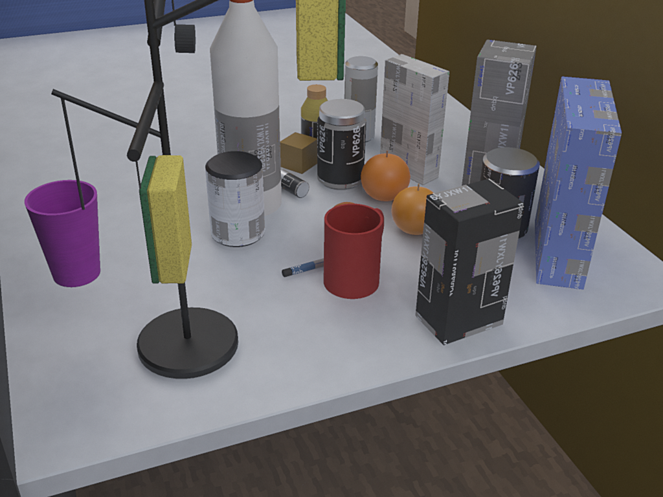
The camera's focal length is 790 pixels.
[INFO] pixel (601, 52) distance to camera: 1.44 meters
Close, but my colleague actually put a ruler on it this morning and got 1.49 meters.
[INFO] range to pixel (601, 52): 1.49 meters
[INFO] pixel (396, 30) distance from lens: 4.38 meters
